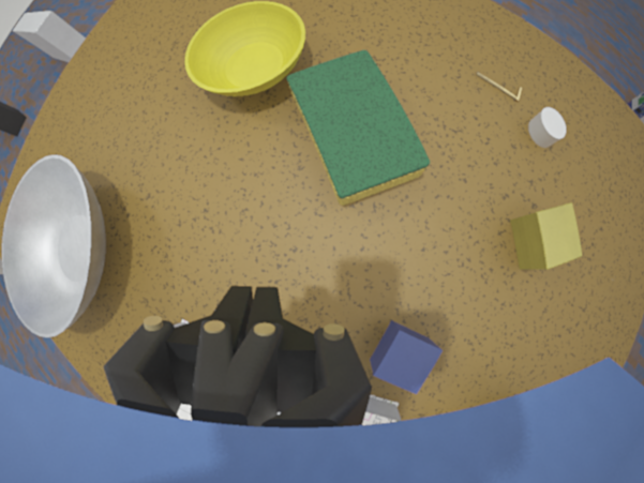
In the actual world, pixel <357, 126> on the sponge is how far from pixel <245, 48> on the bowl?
15.3 centimeters
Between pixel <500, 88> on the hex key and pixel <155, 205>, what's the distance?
34.9 centimeters
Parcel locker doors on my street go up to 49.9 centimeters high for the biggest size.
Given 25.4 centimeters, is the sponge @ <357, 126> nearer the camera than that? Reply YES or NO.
YES
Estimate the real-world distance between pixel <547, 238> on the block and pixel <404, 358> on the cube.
13.6 centimeters
